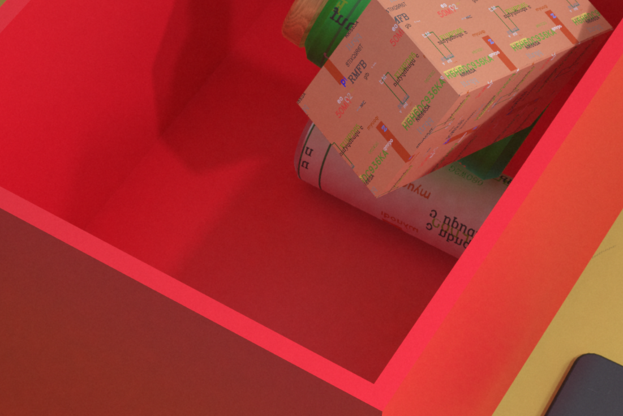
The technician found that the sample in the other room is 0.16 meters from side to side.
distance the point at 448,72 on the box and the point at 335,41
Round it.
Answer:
0.17 meters
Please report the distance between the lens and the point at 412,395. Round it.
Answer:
0.88 meters
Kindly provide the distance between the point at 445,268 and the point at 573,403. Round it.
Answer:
0.11 meters
